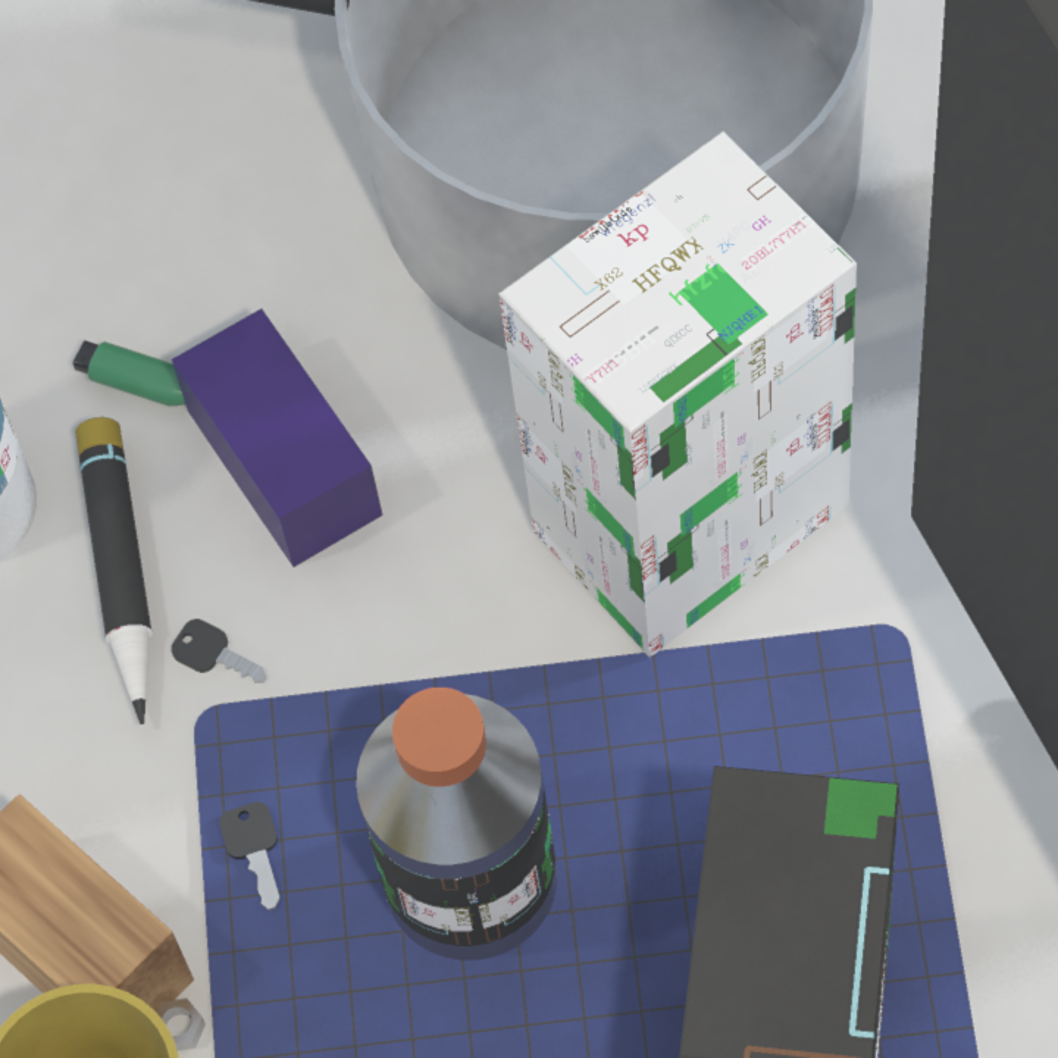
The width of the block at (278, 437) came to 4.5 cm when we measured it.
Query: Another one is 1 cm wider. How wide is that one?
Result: 5.5 cm
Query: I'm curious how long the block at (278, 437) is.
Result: 9.3 cm
